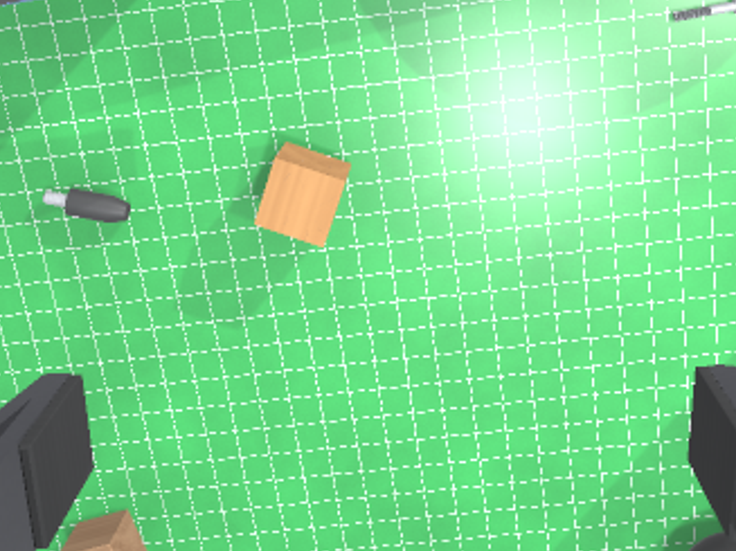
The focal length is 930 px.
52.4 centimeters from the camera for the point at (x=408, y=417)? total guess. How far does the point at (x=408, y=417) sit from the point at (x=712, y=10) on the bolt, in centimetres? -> 22.2 centimeters
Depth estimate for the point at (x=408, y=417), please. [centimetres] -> 43.6 centimeters
